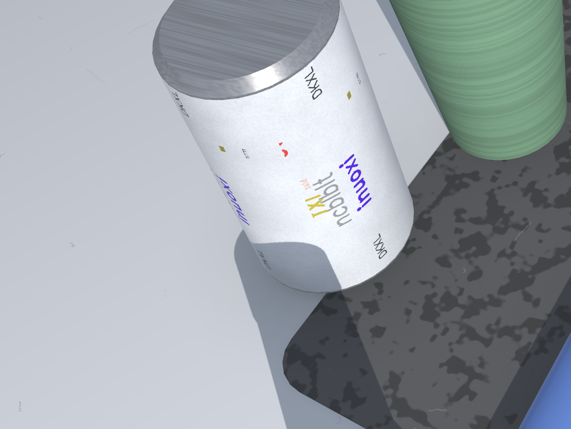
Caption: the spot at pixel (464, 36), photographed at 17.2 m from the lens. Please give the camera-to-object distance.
17.2 m can't be right. It looks like about 17.2 in.
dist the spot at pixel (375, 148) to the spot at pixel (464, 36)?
Close to 2 in.
